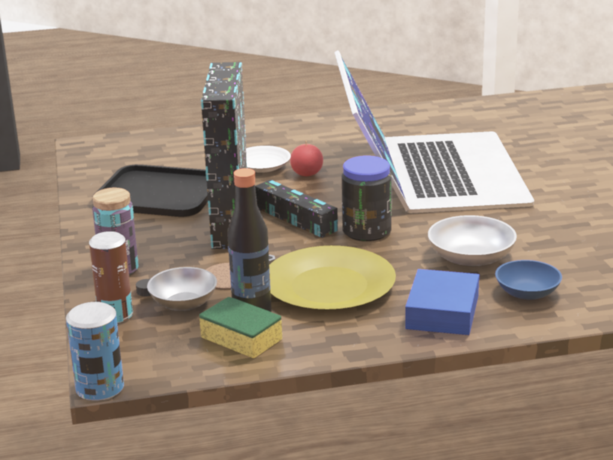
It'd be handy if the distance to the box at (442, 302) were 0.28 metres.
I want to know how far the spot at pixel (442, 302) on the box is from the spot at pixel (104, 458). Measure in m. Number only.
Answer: 1.42
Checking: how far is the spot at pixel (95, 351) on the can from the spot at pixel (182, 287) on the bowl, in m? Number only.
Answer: 0.32
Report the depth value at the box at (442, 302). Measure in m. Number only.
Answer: 1.78
